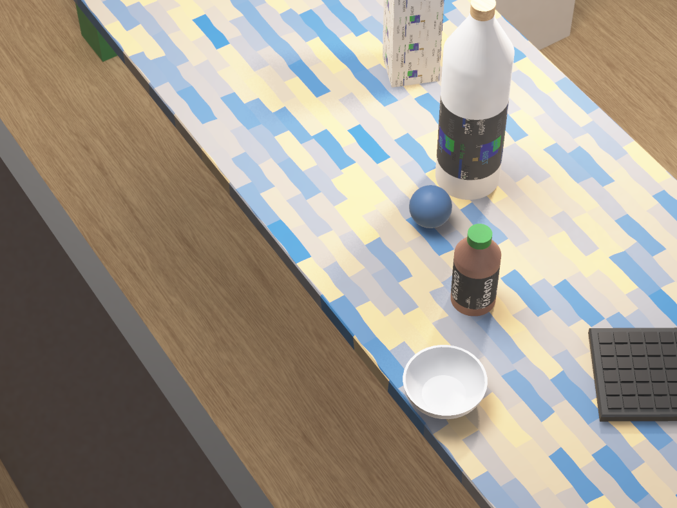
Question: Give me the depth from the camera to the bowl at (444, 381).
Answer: 1.78 meters

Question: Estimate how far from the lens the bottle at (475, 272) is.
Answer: 1.78 meters

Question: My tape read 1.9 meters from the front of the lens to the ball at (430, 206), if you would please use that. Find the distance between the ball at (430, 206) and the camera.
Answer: 1.9 meters

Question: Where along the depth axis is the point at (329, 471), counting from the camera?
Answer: 2.7 meters

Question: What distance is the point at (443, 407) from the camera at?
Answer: 1.76 meters

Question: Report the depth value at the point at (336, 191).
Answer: 1.98 meters

